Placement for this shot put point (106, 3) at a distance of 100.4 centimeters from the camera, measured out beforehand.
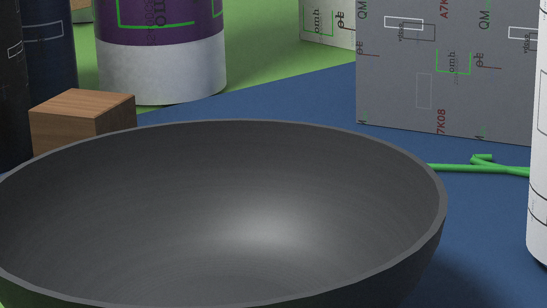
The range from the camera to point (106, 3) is 100.4 centimeters.
